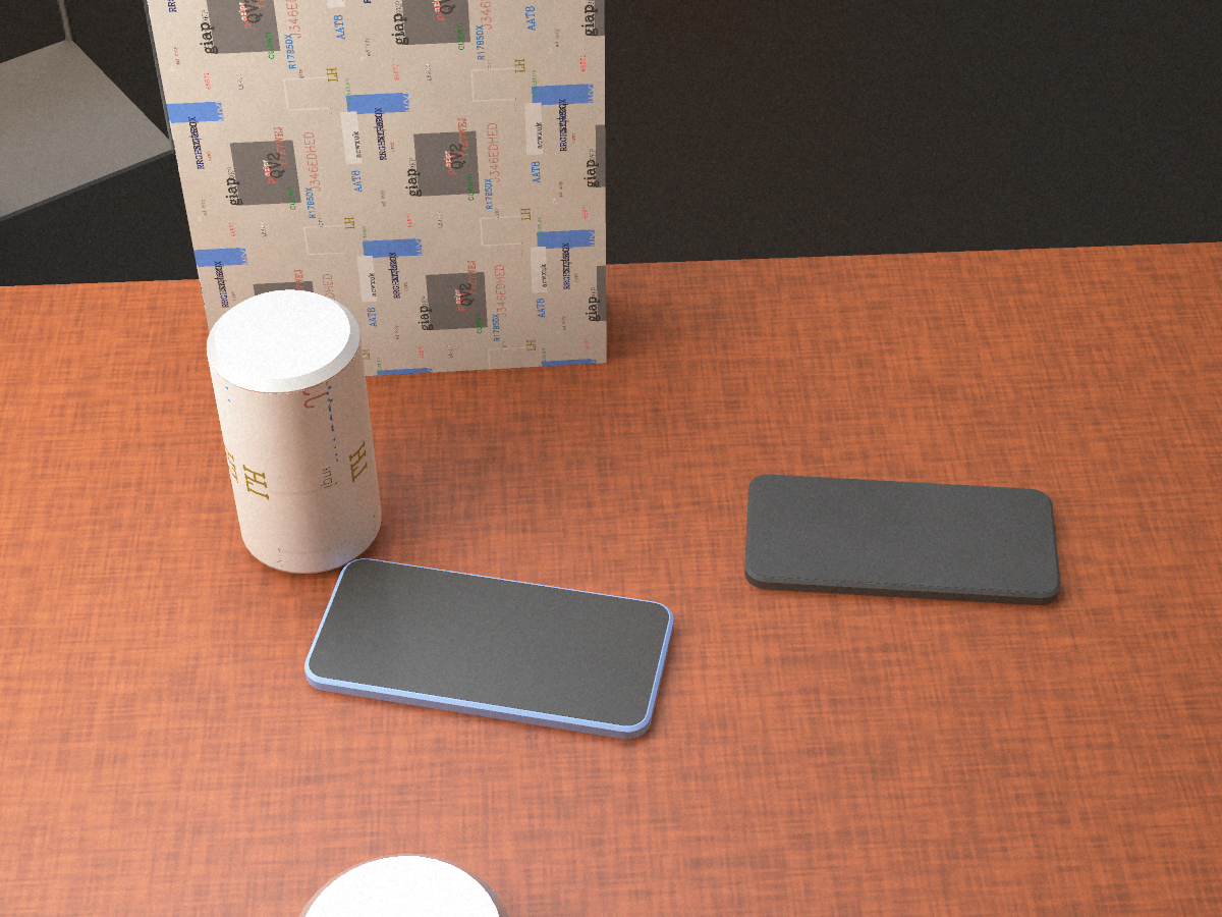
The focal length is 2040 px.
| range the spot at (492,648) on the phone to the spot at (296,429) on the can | 5 in |
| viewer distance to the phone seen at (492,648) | 35 in |
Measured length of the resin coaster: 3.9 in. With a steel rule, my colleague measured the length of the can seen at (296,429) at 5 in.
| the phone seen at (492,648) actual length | 6 in |
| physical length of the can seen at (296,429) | 5 in |
